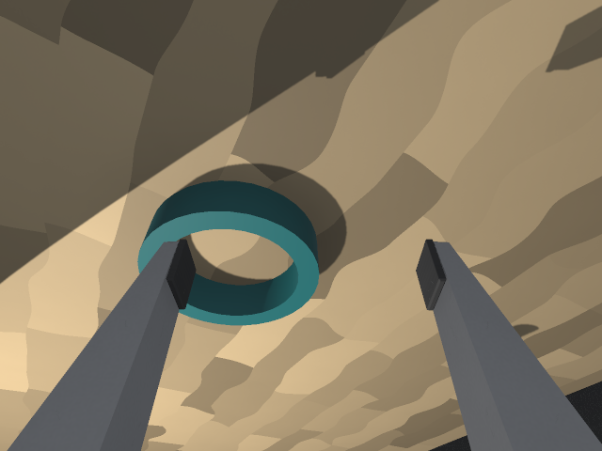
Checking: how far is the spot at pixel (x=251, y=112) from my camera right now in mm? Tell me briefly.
About 164mm from the camera.
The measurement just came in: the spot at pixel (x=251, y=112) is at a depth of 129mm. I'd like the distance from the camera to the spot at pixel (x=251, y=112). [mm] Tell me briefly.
The stated value is 129mm.
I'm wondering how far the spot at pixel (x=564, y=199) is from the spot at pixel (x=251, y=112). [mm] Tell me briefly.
Straight line: 138mm.
